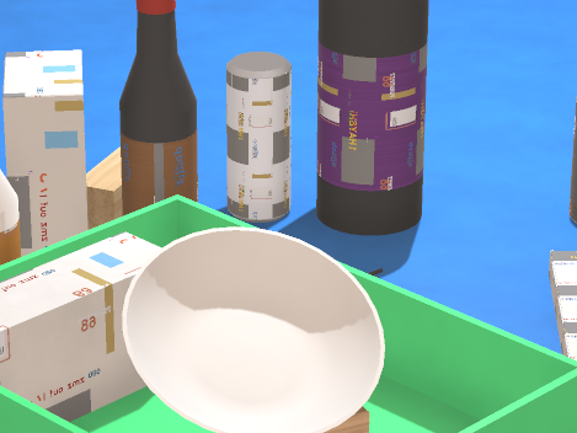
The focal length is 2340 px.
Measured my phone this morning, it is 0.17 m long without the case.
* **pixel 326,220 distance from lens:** 1.94 m.
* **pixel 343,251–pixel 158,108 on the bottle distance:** 0.21 m.
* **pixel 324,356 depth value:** 1.58 m.
